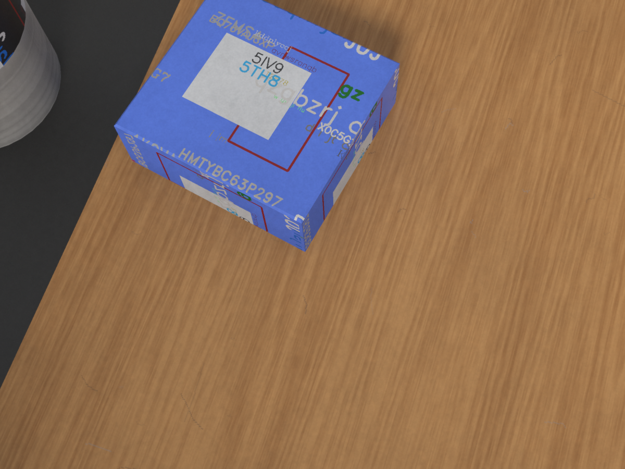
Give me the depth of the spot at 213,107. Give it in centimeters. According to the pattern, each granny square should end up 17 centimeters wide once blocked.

About 29.4 centimeters

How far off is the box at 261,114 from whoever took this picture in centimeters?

About 29.2 centimeters

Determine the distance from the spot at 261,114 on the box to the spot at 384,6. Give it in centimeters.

About 8.4 centimeters

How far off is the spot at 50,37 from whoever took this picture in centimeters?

About 34.3 centimeters

